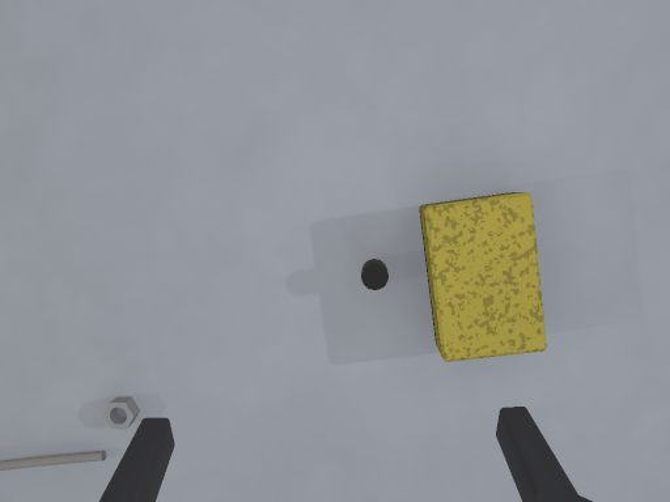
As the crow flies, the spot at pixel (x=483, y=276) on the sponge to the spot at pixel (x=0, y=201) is 32.6 centimetres.
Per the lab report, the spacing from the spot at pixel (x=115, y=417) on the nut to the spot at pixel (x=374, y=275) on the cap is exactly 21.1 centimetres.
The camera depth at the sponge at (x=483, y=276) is 29.7 centimetres.
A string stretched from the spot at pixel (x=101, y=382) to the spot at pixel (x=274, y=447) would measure 13.1 centimetres.
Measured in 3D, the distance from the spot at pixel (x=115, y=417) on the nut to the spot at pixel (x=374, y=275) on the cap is 21.1 centimetres.
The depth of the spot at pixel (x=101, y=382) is 35.6 centimetres.
